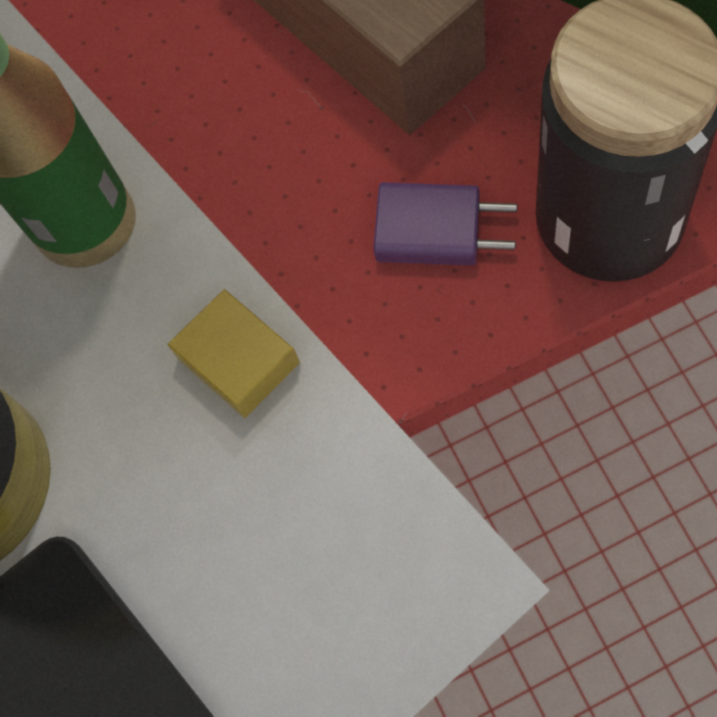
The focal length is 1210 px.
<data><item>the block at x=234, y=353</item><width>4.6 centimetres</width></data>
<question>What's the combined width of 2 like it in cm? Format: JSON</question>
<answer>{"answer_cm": 9.2}</answer>
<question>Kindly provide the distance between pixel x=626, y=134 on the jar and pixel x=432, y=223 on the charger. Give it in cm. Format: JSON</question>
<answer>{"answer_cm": 13.6}</answer>
